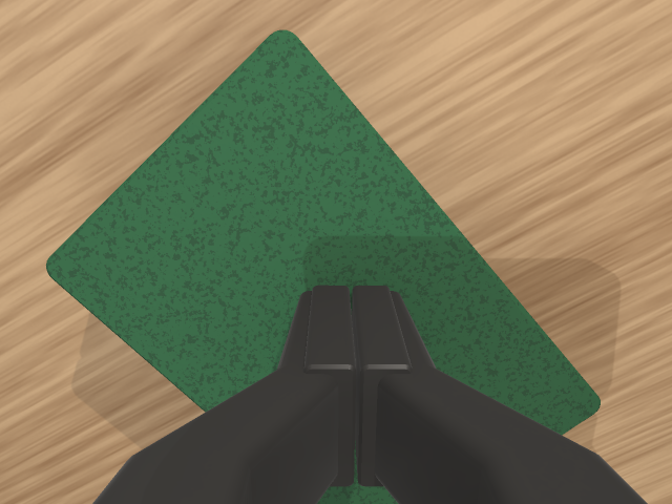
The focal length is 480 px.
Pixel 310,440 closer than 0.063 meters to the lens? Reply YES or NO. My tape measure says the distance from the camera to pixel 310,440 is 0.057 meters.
YES
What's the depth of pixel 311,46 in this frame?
Approx. 0.1 meters
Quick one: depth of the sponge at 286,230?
Approx. 0.084 meters
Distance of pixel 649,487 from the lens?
Approx. 0.136 meters
